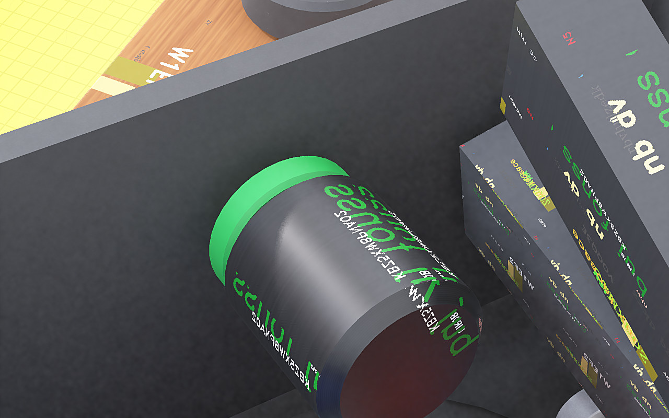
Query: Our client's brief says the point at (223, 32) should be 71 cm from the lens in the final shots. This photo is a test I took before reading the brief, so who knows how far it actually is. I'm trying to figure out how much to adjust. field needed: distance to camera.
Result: About 89.8 cm.
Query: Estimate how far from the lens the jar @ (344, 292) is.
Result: About 50.6 cm.
